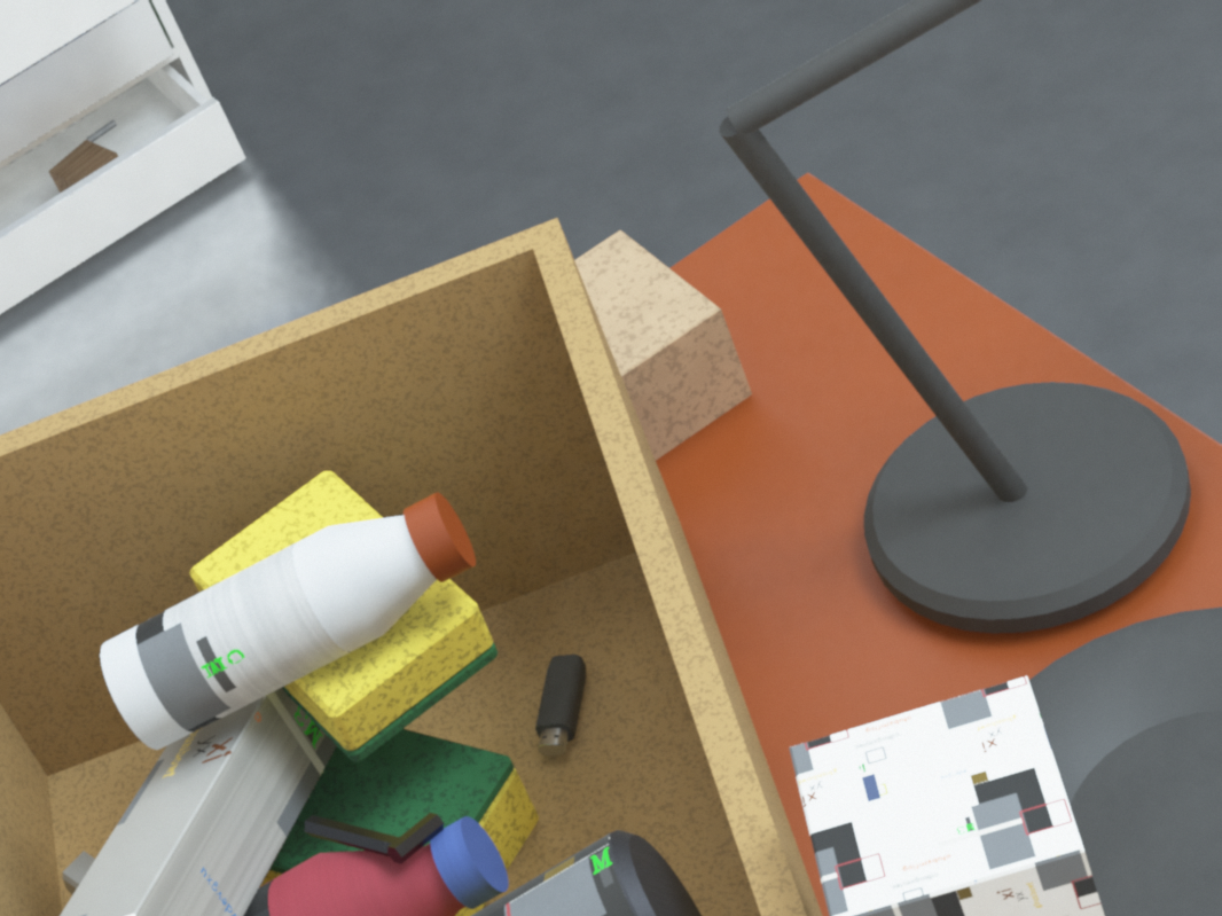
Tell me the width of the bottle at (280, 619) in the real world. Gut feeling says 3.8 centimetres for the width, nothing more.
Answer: 4.3 centimetres
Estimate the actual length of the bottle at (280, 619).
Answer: 14.1 centimetres
